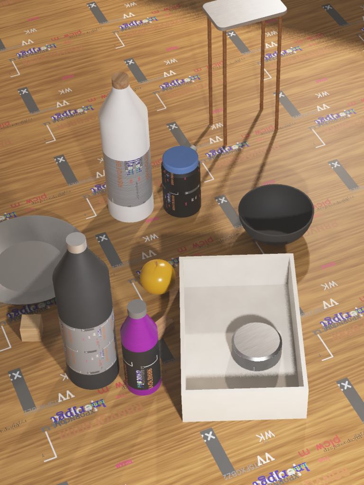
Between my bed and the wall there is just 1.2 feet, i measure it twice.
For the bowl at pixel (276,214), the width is 0.5 feet.
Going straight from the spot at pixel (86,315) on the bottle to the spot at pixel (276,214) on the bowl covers 1.8 feet.
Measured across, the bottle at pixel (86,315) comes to 0.3 feet.
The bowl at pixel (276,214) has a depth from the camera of 7.2 feet.
